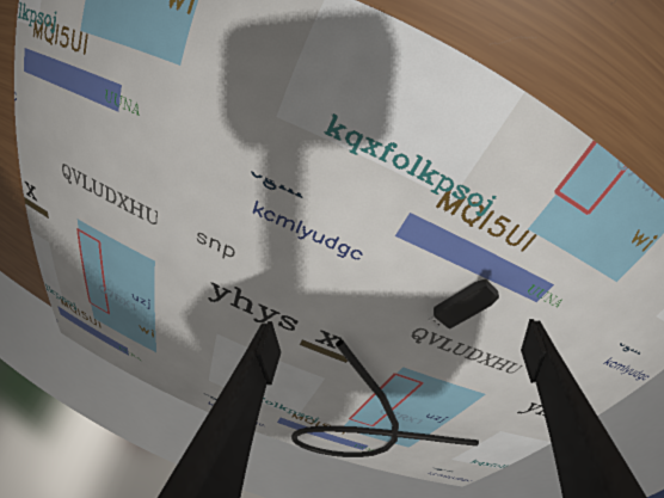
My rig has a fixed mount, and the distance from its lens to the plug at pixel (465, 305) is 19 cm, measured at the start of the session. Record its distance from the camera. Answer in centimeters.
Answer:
19 cm
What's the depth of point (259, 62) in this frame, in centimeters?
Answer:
15 cm
